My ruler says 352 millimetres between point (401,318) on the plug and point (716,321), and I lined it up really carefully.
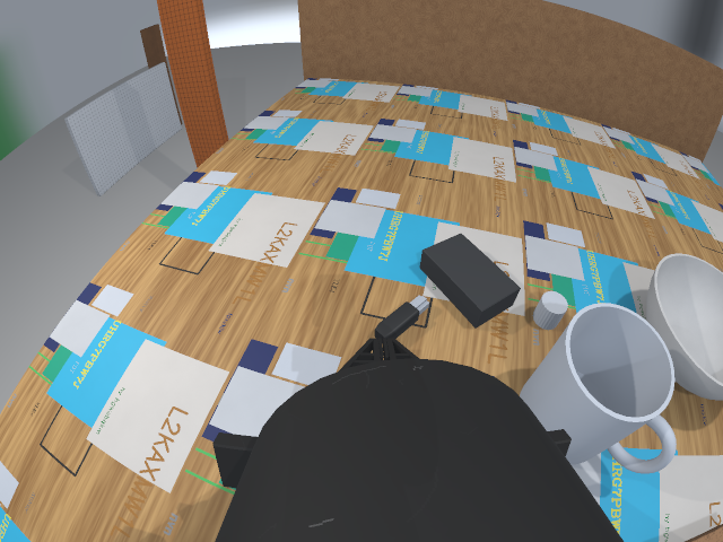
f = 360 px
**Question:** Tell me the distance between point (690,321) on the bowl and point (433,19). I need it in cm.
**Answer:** 68.6 cm

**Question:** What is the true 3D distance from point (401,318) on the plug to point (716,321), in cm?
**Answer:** Using the given value, 35.2 cm.

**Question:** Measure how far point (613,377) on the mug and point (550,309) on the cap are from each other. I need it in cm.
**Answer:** It comes to 8 cm.

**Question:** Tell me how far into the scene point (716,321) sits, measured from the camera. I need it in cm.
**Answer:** That's 25.7 cm.

